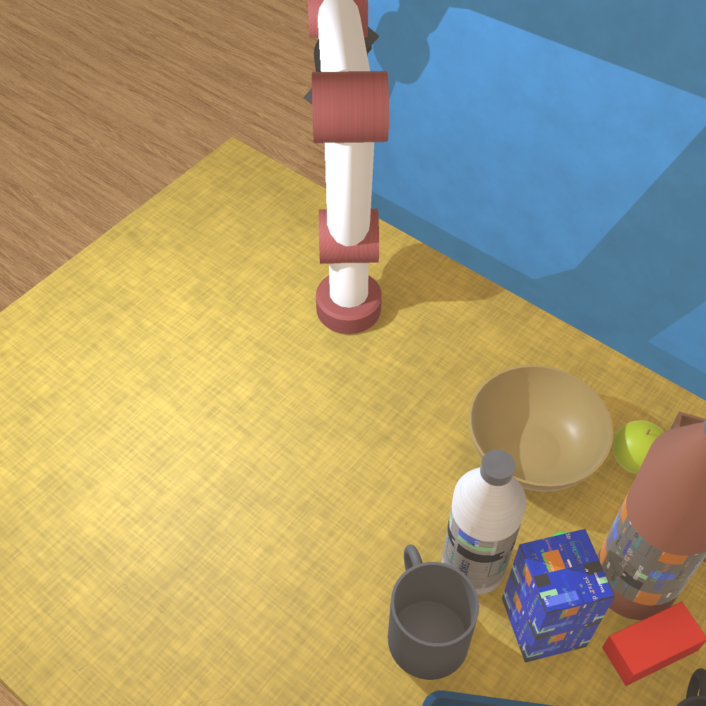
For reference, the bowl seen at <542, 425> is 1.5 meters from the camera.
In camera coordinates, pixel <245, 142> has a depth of 3.173 meters.
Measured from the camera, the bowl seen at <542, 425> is 1.5 meters away.
